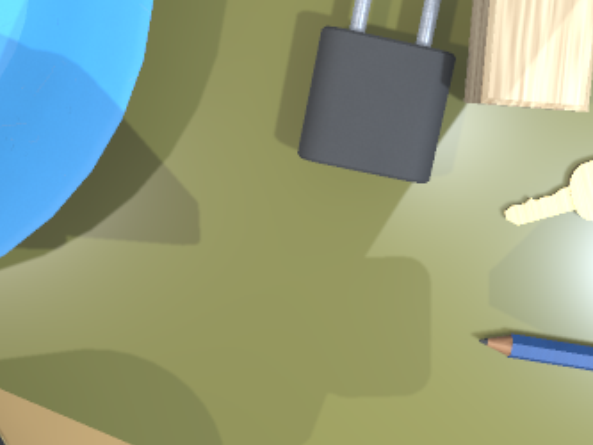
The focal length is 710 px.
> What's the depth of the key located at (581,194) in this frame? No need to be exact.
20 centimetres
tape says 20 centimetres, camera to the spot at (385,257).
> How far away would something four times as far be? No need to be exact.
80 centimetres
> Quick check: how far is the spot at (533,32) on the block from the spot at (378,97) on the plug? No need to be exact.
4 centimetres
